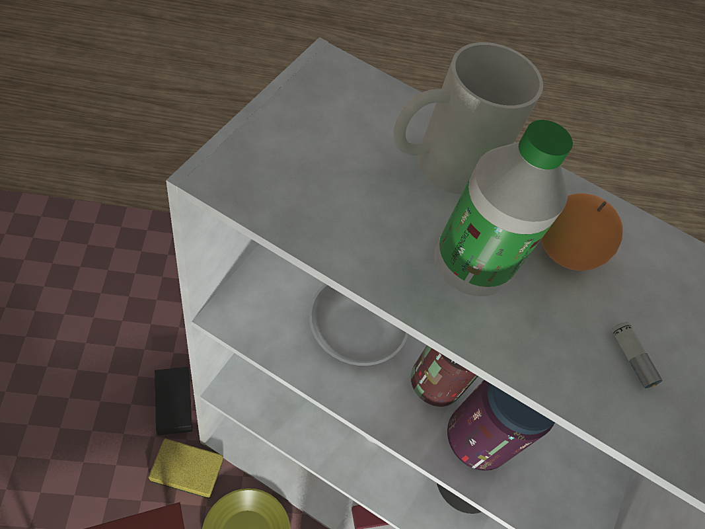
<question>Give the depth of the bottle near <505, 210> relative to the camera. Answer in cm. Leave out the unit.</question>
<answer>40.6</answer>
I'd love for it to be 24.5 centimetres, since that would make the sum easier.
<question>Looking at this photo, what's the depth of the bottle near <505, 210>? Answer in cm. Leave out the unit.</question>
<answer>40.6</answer>
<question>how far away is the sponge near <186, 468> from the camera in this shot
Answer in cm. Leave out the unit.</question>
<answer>105.9</answer>
